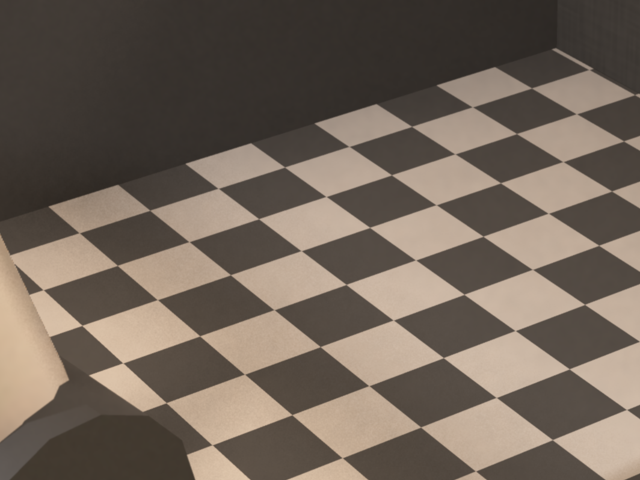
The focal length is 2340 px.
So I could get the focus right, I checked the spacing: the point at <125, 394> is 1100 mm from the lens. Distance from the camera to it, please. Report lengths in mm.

1100

